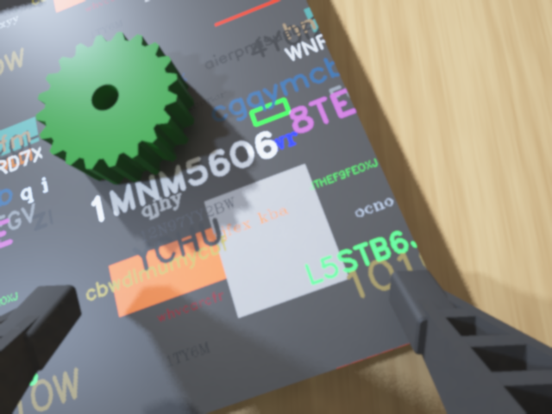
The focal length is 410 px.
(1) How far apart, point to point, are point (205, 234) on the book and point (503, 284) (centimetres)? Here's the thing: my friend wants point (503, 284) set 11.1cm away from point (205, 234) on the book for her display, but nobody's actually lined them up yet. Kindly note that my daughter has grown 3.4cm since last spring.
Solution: Just about 8.1cm.
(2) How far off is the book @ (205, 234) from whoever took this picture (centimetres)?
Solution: It's roughly 11.2cm from the lens.
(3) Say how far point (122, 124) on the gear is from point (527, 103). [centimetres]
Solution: The distance is about 11.6cm.
